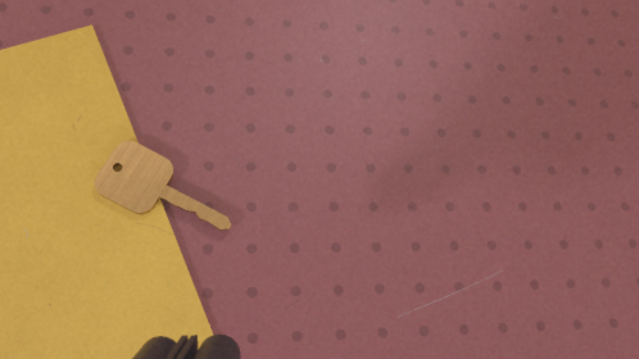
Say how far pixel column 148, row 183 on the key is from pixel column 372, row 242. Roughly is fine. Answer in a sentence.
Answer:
The Euclidean distance from pixel column 148, row 183 on the key to pixel column 372, row 242 measures 10 centimetres.
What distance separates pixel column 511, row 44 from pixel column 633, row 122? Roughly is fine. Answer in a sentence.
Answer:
Measured point to point, pixel column 511, row 44 and pixel column 633, row 122 are 8 centimetres apart.
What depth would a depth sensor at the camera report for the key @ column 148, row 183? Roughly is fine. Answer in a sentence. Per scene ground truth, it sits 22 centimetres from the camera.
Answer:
The camera is separated from the key @ column 148, row 183 by 22 centimetres.
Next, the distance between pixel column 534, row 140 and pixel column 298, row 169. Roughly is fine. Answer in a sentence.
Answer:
Measured in 3D, the distance from pixel column 534, row 140 to pixel column 298, row 169 is 12 centimetres.
